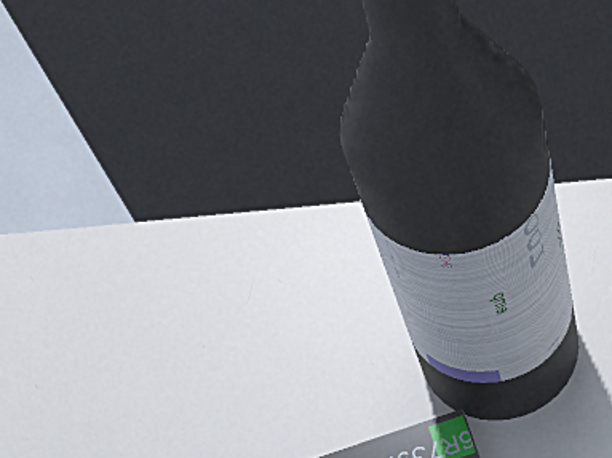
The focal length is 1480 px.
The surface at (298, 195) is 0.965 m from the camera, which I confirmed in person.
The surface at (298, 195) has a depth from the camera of 0.965 m.
